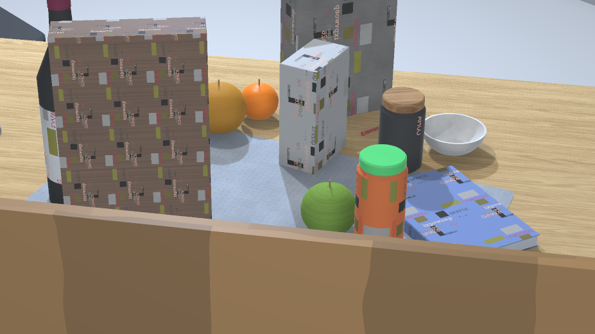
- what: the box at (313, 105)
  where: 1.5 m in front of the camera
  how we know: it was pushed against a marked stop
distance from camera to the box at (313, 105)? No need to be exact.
1.5 m

